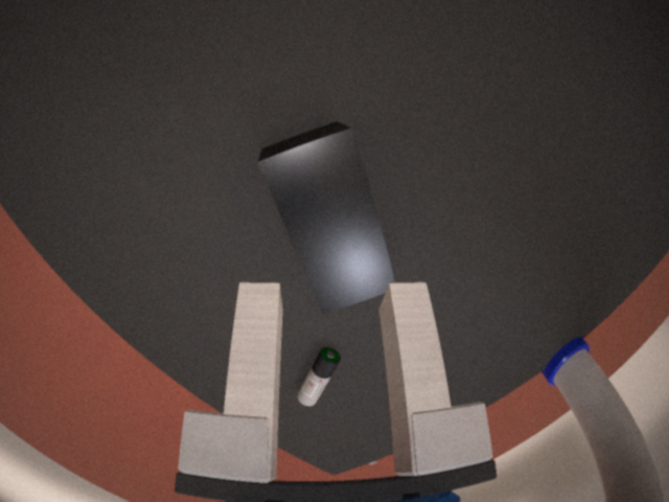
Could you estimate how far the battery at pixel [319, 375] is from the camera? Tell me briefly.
Looks like 10.9 inches.
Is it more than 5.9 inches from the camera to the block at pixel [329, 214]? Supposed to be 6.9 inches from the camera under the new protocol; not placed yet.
Yes.
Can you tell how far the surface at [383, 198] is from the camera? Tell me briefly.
Roughly 8.9 inches.
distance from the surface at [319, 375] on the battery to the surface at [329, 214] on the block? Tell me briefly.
Straight line: 6.7 inches.
